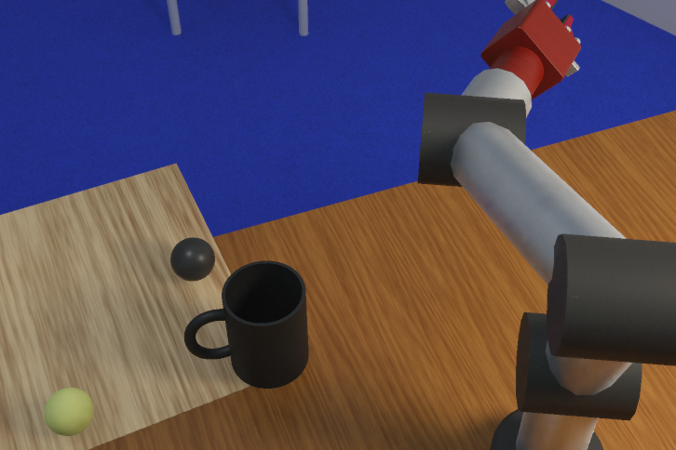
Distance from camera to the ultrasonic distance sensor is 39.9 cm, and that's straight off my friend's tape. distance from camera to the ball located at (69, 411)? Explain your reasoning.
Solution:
Real size ≈ 3.9 cm
Endpoints: (44, 411), (93, 411)
Size in pixels = 93 − 44 = 49 px
Focal length ≈ 920 px
Distance from the camera = focal length × real size / size in pixels = 920 × 3.9 / 49 = 73.2 cm
